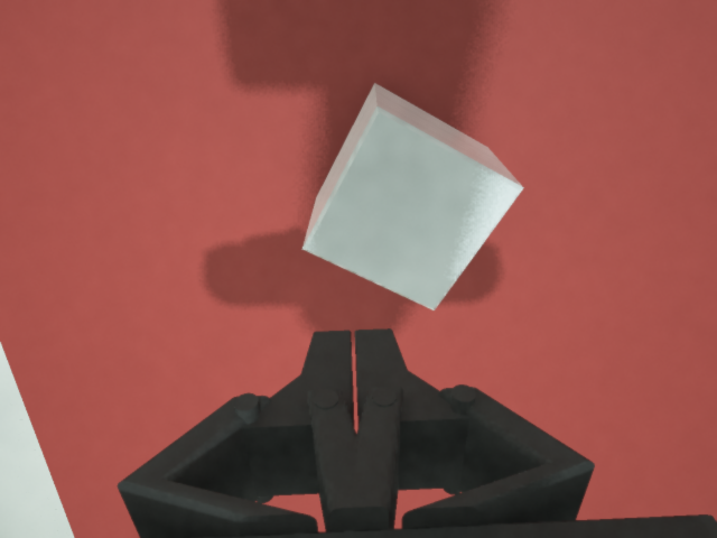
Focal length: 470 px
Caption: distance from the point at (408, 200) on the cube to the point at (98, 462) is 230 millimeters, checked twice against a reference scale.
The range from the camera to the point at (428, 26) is 149 millimeters.
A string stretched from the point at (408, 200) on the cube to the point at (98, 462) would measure 230 millimeters.
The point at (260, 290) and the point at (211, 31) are 97 millimeters apart.
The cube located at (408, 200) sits 129 millimeters from the camera.
